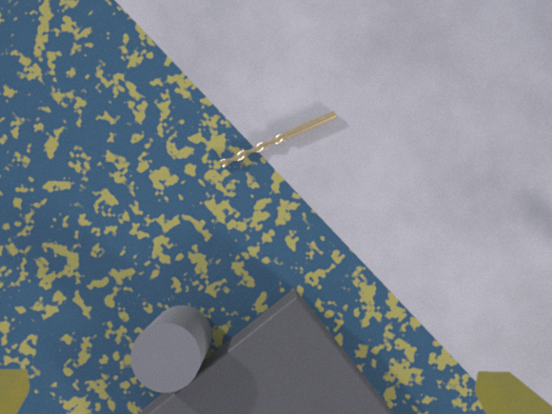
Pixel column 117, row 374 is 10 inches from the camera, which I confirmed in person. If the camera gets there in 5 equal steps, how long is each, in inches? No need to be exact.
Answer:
2
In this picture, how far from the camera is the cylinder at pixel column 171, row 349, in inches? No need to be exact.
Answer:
9
